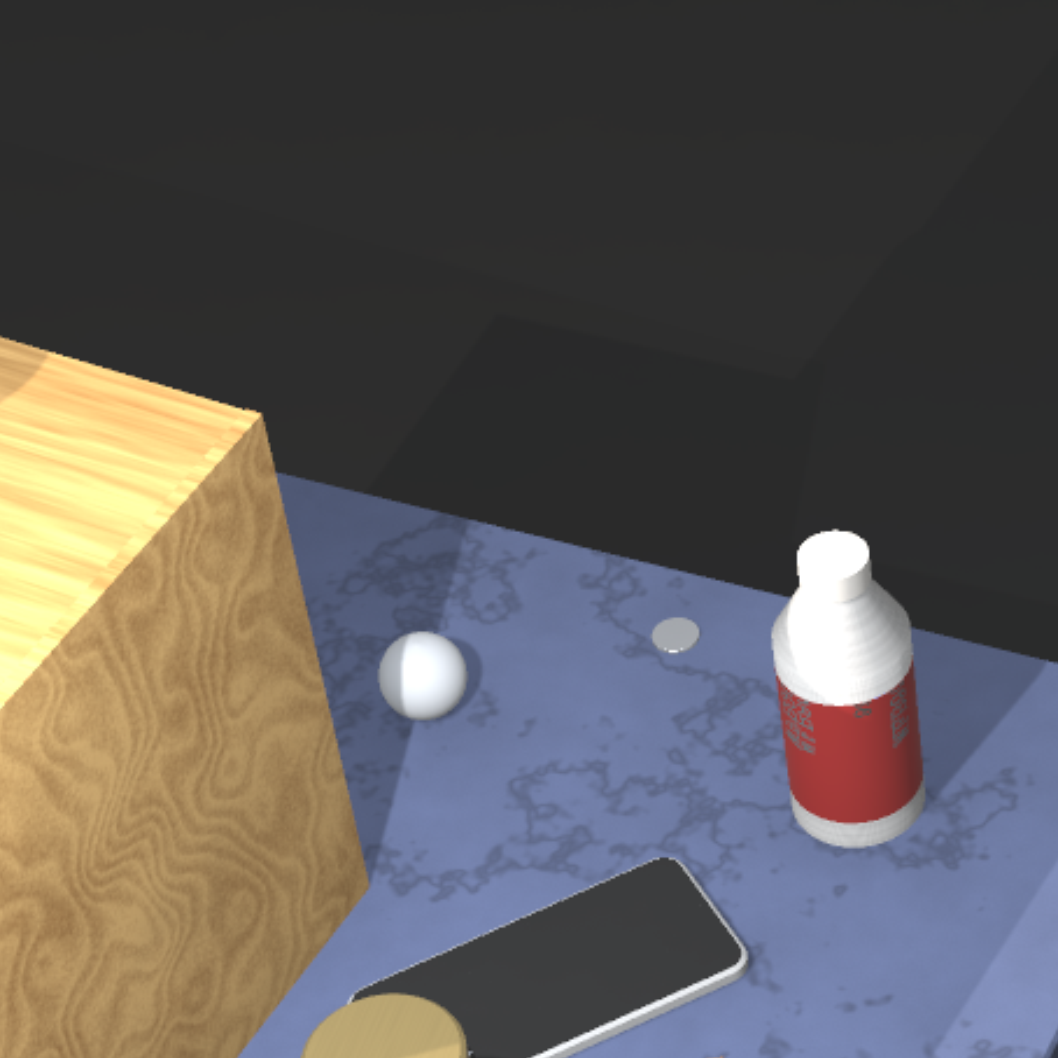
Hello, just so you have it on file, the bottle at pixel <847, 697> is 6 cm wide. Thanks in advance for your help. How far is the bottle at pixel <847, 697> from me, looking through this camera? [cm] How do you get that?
True size = 6.0 cm (as stated)
Opposite edges: (779, 695), (914, 683)
Size in the image = sqrt((914 - 779)^2 + (695 - 683)^2) = 136 px
Focal length ≈ 4210 px
Depth = focal length * true size / size in the image = 4210 * 6.0 / 136 = 185.7 cm
